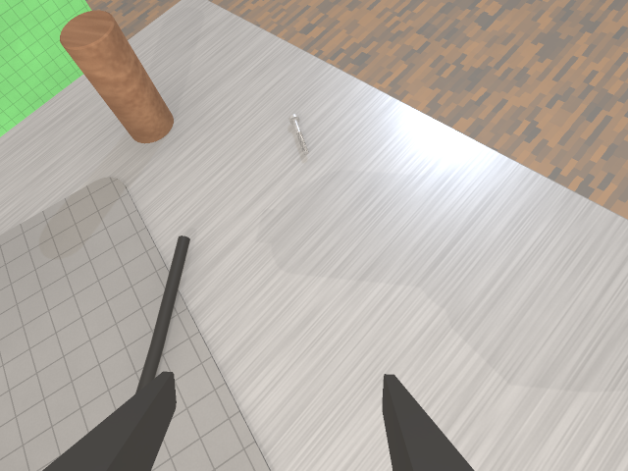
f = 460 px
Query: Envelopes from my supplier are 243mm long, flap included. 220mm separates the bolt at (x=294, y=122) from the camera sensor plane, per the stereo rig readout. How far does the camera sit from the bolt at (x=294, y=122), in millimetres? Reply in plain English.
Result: The z-distance from the camera to the bolt at (x=294, y=122) is 220mm.
